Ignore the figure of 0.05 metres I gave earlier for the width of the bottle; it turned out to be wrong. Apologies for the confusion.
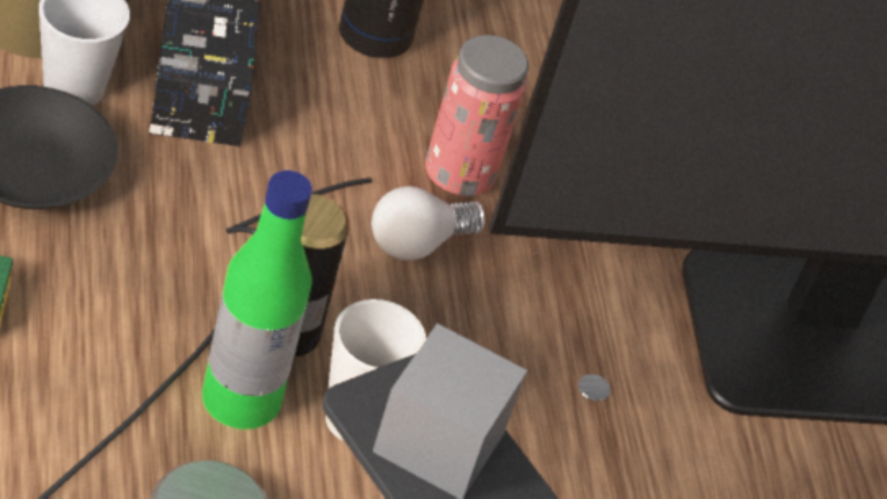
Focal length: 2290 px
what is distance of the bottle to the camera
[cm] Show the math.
Physical span: about 5.9 cm
Endpoints: (223, 290), (304, 308)
Span in pixels = sqrt((304 - 223)^2 + (308 - 290)^2) = 83 px
Distance from the camera = focal length * physical span / span in pixels = 2290 * 5.9 / 83 = 162.8 cm
